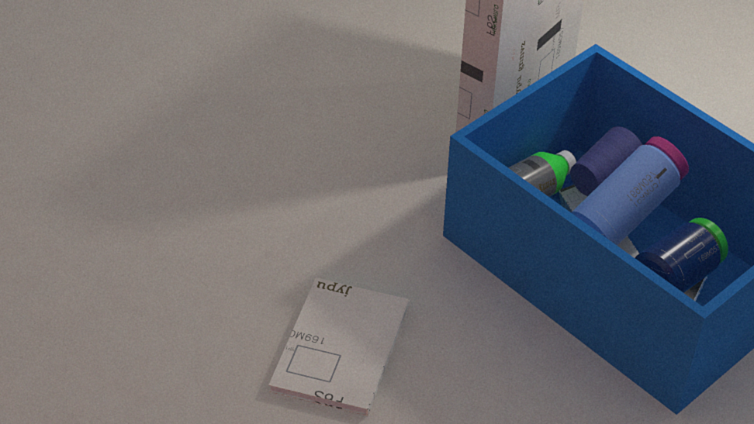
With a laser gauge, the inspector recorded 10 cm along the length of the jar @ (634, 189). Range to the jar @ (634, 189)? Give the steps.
Physical size = 10.0 cm (from the question)
Endpoints: (594, 228), (676, 149)
Size in pixels = √((676 − 594)² + (228 − 149)²) = 114 px
Focal length ≈ 1410 px
Depth = focal length × physical size ÷ size in pixels = 1410 × 10.0 ÷ 114 = 123.7 cm
